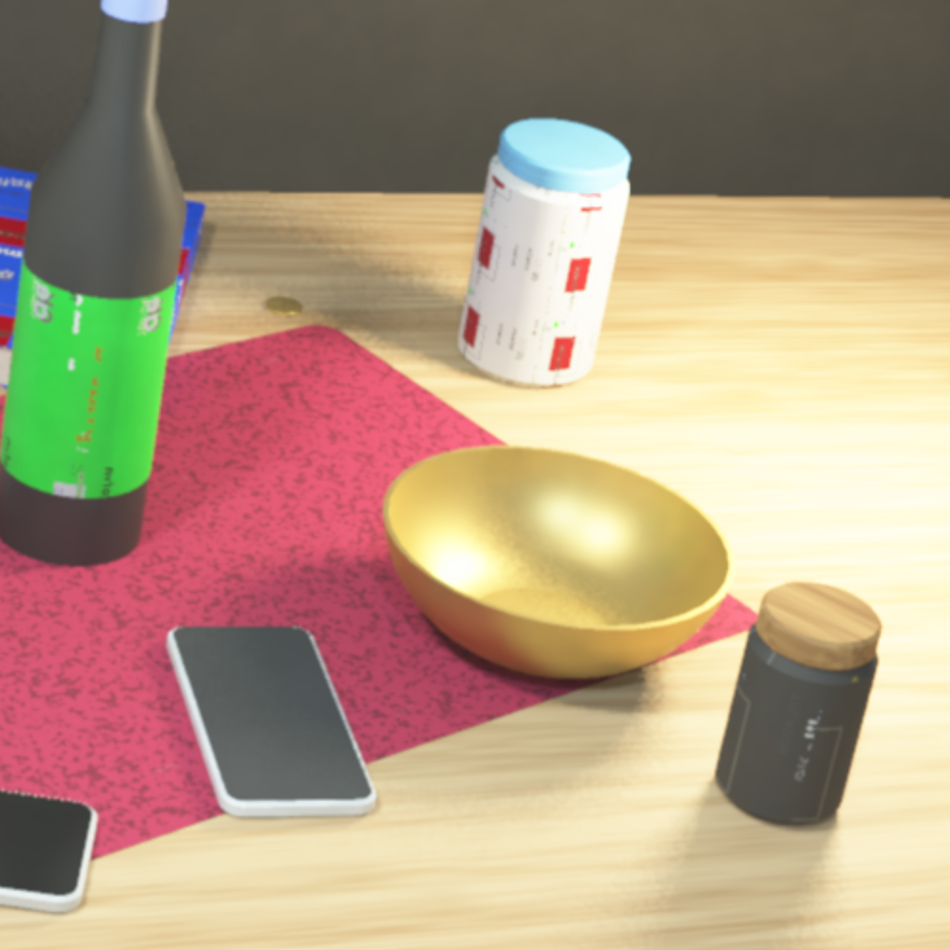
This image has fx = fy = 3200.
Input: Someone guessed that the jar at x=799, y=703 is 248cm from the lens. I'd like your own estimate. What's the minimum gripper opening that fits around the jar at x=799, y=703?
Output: About 6cm
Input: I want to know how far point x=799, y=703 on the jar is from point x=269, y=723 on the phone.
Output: About 25cm
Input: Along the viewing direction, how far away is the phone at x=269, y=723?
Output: About 149cm
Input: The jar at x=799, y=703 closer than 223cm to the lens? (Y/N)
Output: Y
